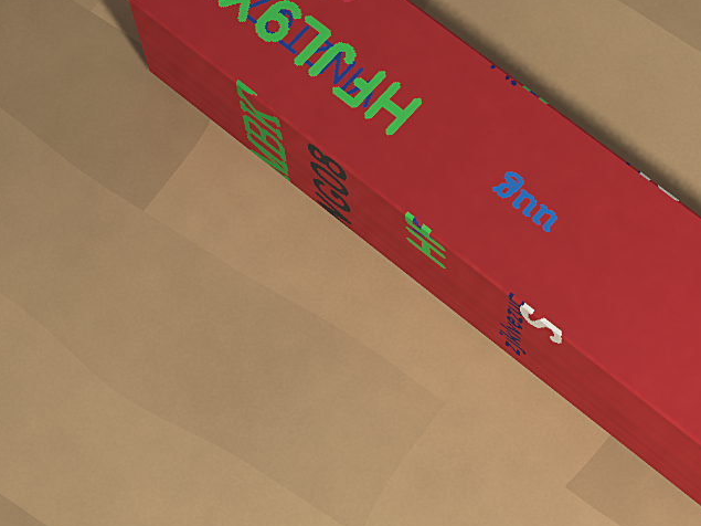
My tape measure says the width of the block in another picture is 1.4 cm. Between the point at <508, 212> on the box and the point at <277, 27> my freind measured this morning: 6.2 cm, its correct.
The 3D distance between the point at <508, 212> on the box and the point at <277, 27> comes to 6.2 cm.
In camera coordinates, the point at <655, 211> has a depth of 41.5 cm.
